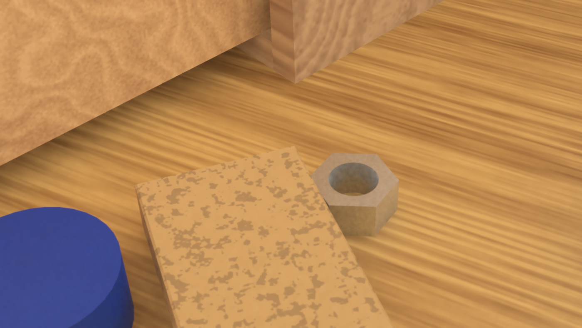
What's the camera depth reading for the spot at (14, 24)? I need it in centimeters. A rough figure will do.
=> 27
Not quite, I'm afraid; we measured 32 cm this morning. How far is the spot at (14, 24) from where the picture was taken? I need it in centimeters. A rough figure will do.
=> 32
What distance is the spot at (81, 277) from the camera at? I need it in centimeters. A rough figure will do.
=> 28
